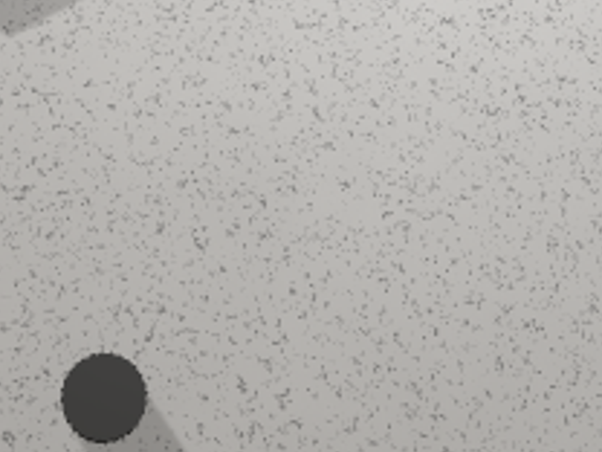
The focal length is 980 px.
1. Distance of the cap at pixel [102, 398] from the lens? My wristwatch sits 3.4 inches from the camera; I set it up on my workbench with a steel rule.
The depth is 9.5 inches.
